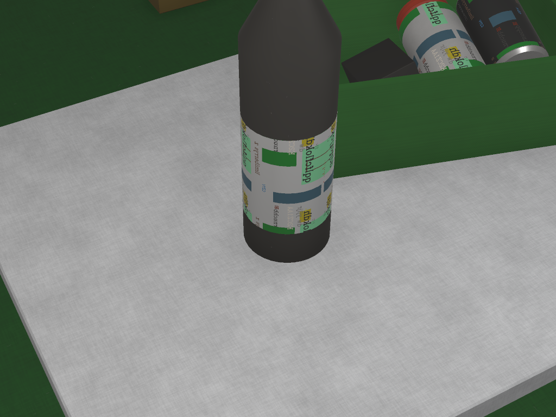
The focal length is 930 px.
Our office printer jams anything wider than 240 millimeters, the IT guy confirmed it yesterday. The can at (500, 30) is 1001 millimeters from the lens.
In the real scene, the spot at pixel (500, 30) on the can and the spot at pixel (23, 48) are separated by 1569 millimeters, point to point.
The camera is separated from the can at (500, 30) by 1001 millimeters.
